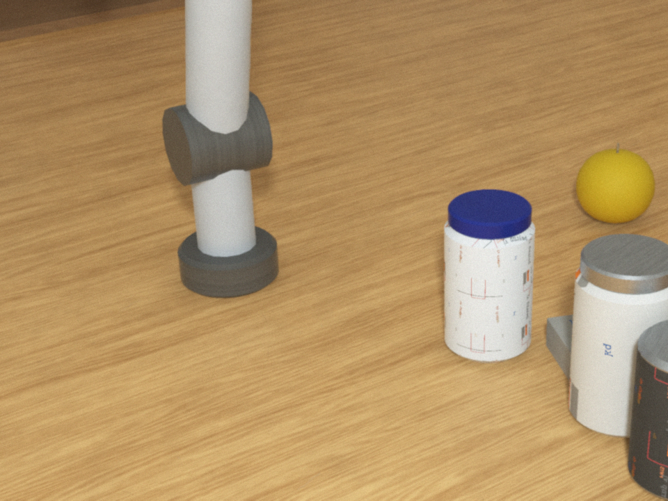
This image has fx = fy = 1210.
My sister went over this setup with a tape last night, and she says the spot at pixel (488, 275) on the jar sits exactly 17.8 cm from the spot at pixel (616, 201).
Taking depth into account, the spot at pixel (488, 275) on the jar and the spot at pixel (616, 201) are 17.8 cm apart.
